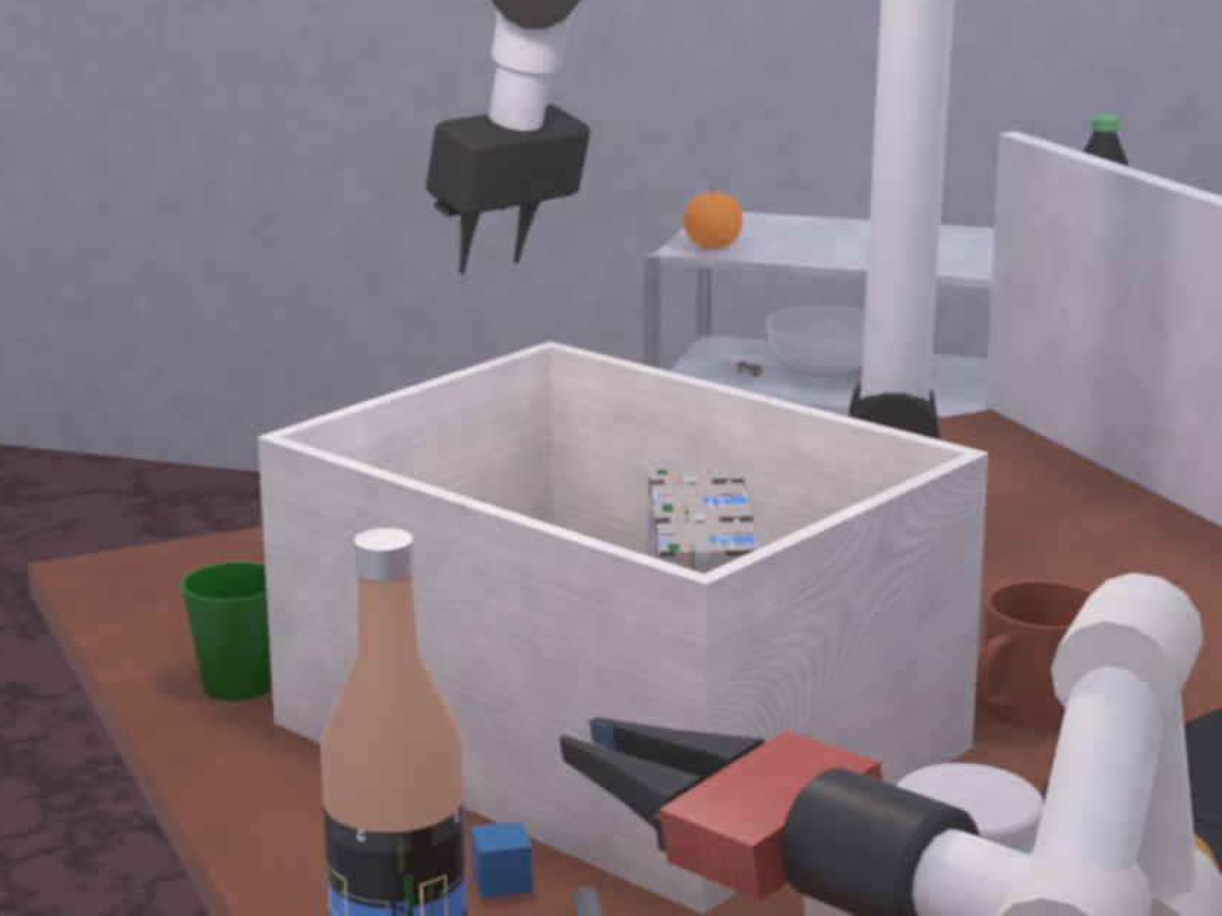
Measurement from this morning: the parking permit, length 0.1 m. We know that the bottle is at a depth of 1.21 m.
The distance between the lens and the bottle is 1.21 m.
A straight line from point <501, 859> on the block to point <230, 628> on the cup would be 0.34 m long.
